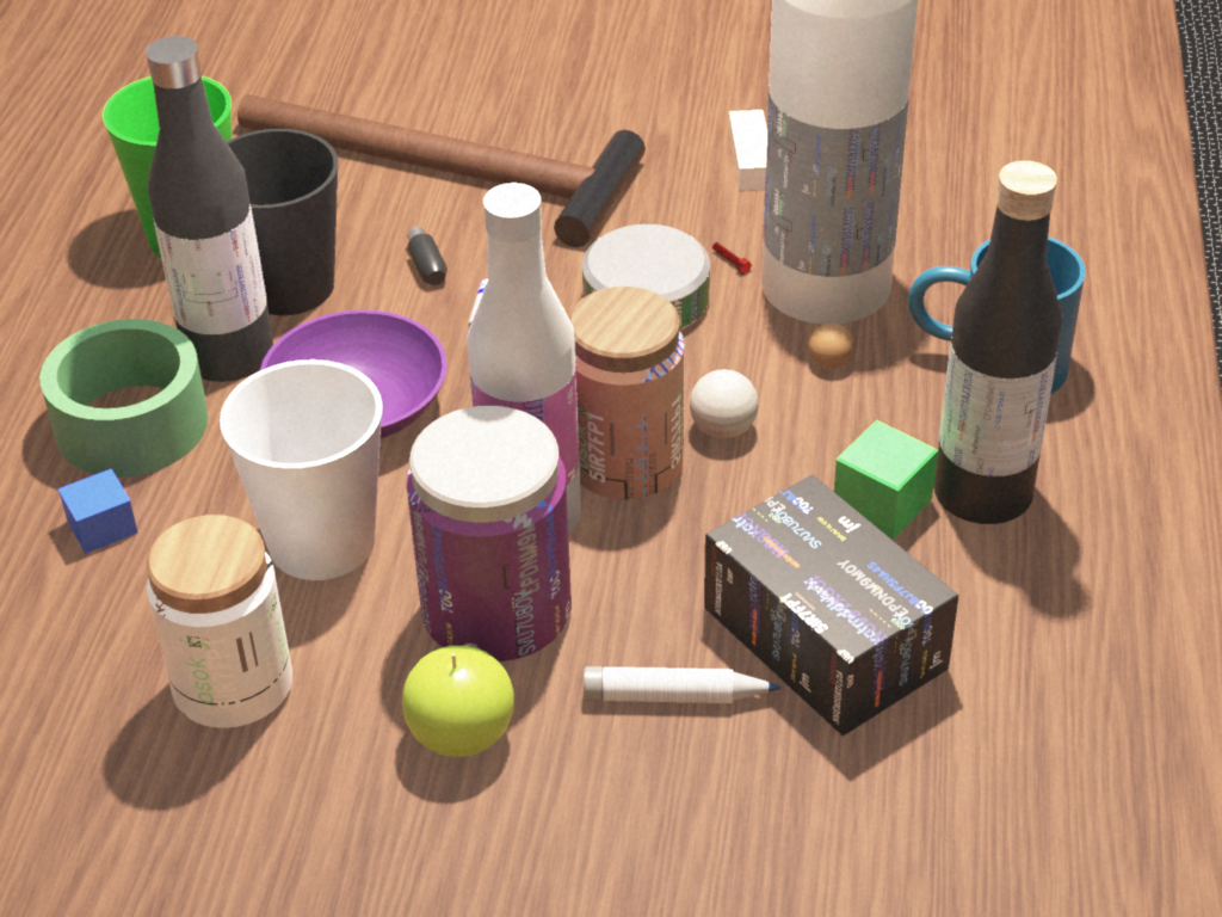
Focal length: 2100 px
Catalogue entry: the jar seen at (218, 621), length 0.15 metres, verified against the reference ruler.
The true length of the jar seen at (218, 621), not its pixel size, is 0.15 metres.
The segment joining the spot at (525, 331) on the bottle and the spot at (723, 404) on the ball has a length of 0.235 metres.
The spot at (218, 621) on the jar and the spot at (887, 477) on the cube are 0.503 metres apart.
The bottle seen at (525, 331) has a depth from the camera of 1.456 metres.
